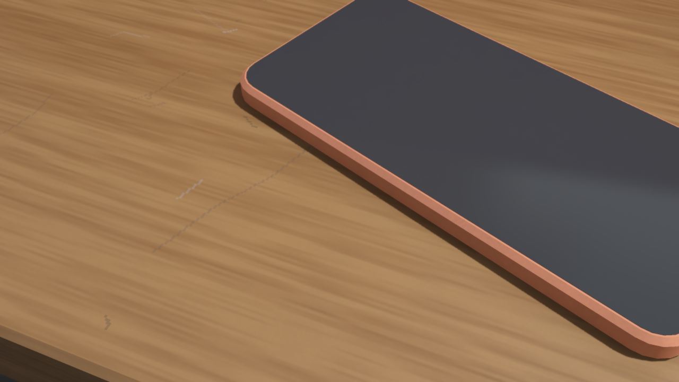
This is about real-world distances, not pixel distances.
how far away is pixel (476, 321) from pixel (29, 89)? 16.2 cm.
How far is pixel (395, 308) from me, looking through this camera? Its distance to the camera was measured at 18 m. About 18 cm, going by the photo. Is 18 m a typo?
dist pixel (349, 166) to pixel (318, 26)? 6.2 cm.
